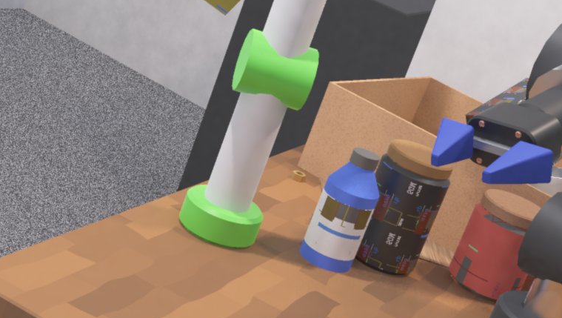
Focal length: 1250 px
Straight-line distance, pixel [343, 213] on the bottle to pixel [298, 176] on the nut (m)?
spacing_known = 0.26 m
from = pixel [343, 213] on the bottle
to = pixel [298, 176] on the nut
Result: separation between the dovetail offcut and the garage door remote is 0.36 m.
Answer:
0.26
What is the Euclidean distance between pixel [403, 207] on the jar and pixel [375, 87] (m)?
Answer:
0.375
